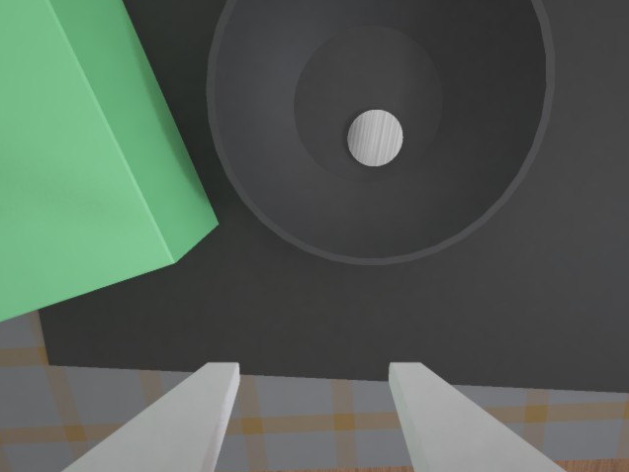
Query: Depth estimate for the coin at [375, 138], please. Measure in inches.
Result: 6.7
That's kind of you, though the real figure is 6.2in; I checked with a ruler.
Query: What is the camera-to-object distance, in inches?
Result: 6.2
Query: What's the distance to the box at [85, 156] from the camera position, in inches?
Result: 4.5
